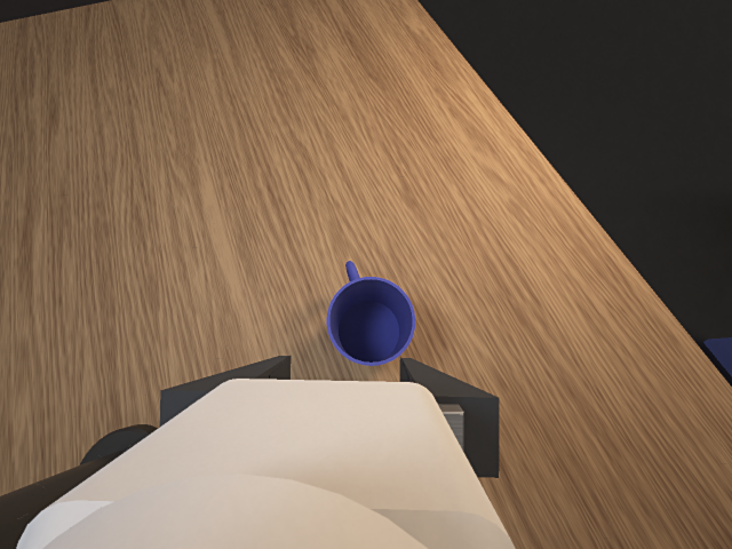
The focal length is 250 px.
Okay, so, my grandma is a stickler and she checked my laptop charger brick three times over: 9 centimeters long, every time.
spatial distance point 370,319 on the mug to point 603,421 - 31.1 centimeters
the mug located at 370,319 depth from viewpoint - 34.6 centimeters
